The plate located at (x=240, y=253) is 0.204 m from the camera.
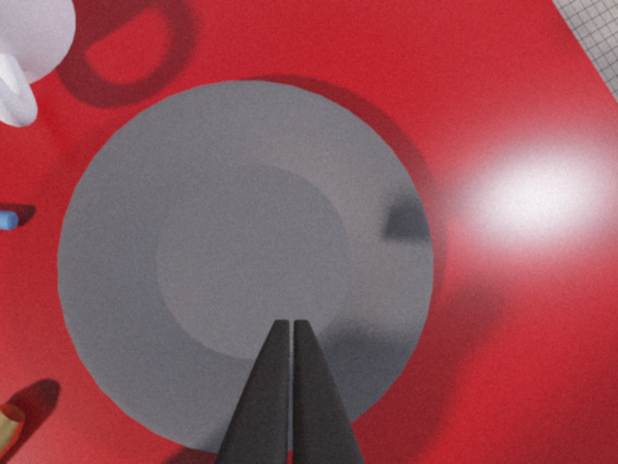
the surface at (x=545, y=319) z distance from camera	0.239 m
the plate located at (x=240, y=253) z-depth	0.204 m
